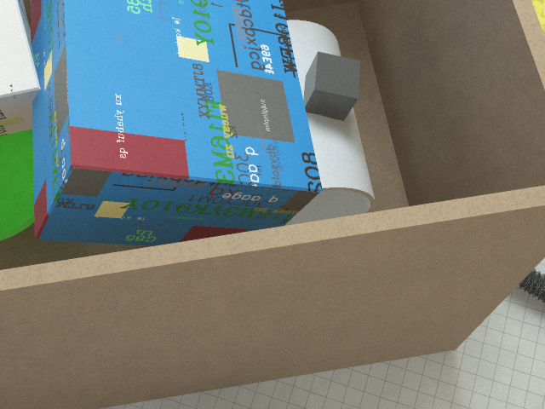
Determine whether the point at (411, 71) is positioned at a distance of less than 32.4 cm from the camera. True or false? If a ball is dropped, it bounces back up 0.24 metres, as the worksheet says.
false
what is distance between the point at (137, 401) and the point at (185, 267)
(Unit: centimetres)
approximately 21.9 cm
